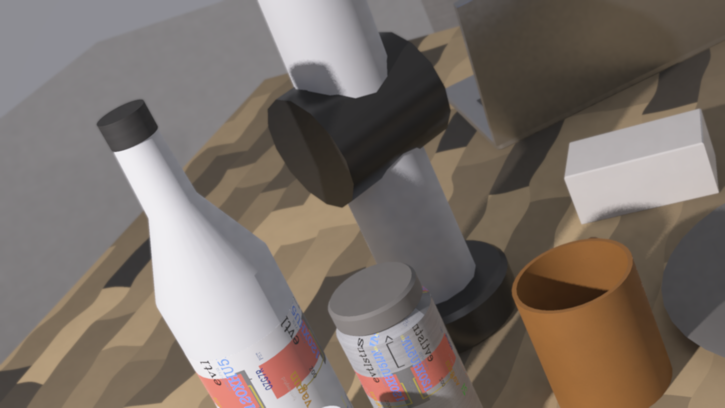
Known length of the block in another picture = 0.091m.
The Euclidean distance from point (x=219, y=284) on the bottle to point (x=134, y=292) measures 0.565m.
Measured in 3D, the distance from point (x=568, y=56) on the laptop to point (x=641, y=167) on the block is 0.209m.
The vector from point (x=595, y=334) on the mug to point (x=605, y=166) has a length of 0.249m.
